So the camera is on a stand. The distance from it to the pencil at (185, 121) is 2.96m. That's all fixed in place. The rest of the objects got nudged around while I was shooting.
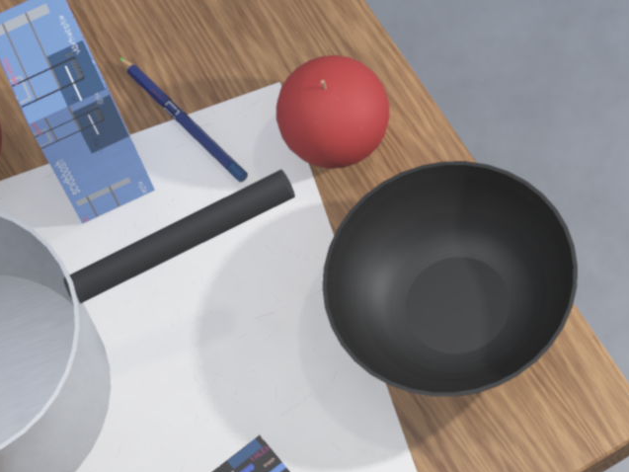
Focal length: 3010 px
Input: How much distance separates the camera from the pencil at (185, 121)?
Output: 2.96m
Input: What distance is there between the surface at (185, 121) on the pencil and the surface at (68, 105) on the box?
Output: ~0.23m
